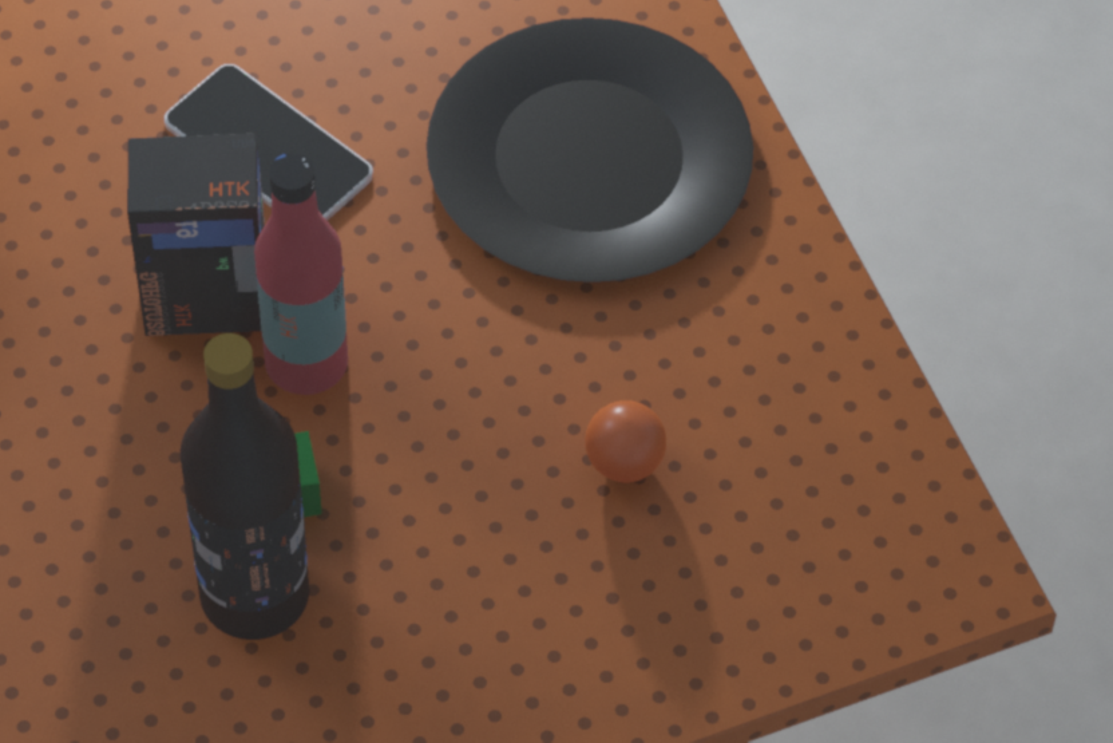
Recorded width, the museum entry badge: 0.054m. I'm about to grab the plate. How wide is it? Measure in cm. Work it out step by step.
Distance ≈ 264.1 cm
Edges: (427, 149), (752, 149)
Span in the image = 752 - 427 = 325 px
Focal length ≈ 3560 px
Physical span = distance * span in the image / focal length = 264.1 * 325 / 3560 = 24.1 cm
